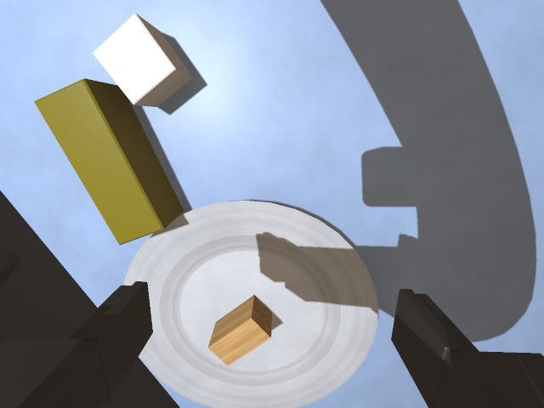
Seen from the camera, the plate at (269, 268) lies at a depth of 10.7 inches.
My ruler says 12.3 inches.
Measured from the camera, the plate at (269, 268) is 12.3 inches away.
